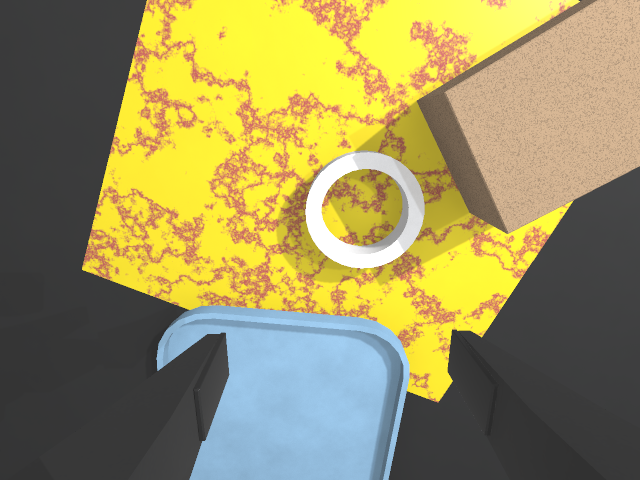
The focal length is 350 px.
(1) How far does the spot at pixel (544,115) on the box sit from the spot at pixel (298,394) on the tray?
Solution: around 345 mm
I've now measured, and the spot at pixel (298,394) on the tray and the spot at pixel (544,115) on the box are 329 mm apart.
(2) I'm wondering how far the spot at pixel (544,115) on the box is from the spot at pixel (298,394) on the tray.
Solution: 329 mm
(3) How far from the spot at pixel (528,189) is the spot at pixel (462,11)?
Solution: around 145 mm
